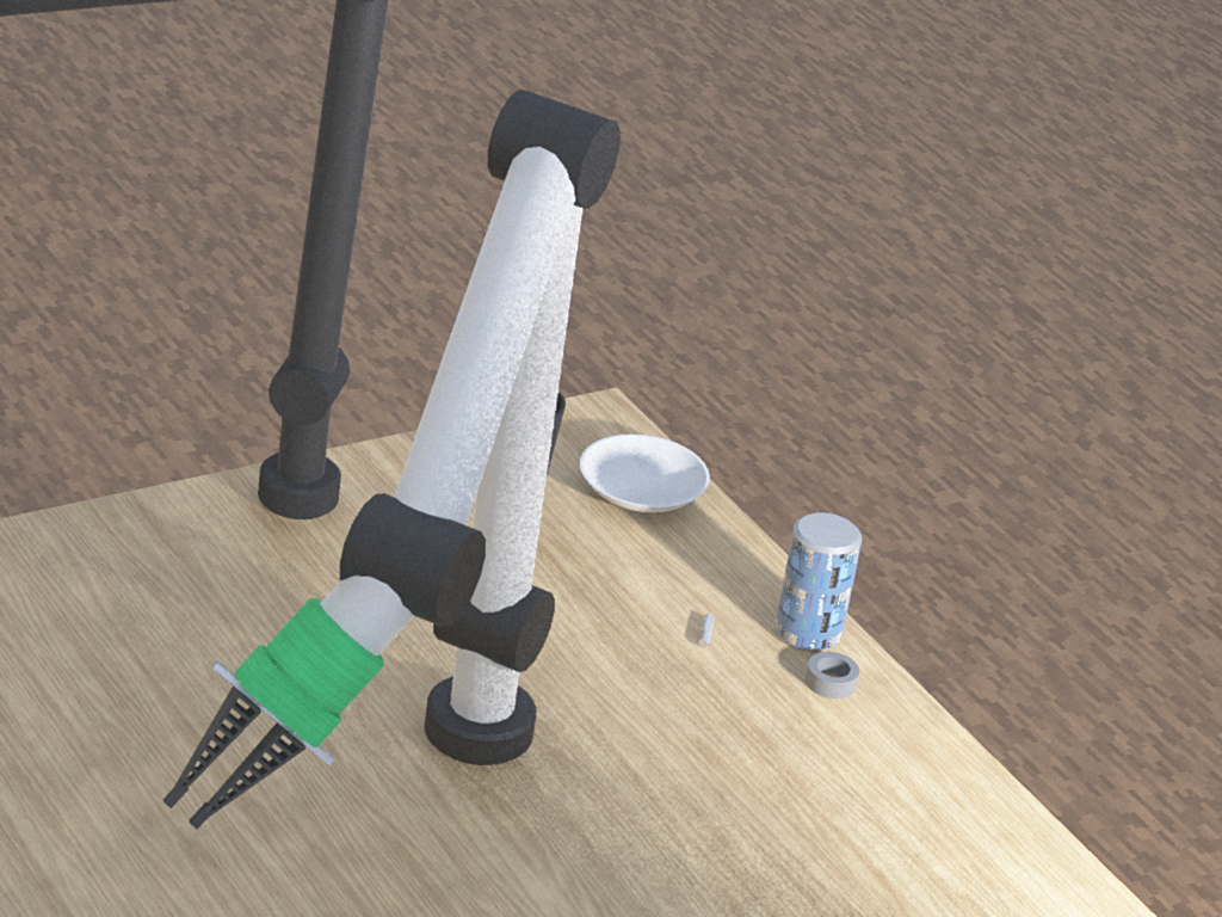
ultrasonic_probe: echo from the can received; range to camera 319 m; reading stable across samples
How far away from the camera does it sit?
About 319 centimetres, going by the photo. Is 319 m a typo?
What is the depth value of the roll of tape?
About 317 centimetres.
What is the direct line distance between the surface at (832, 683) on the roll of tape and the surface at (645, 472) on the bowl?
roughly 39 centimetres
